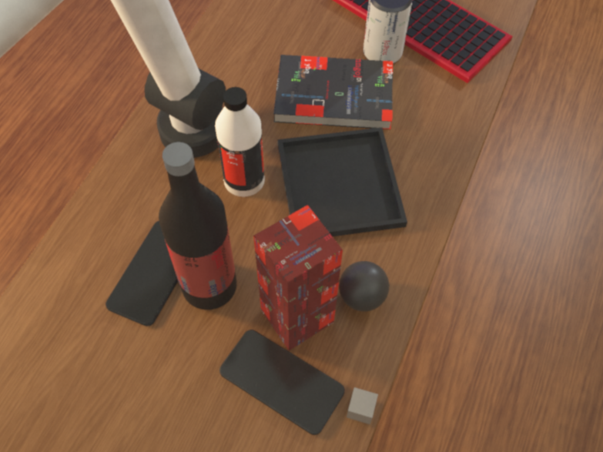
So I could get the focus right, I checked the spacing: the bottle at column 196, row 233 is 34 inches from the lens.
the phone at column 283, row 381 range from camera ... 38.8 inches
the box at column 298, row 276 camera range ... 32.5 inches
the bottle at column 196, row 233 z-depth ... 34 inches
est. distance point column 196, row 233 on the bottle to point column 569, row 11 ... 80 inches
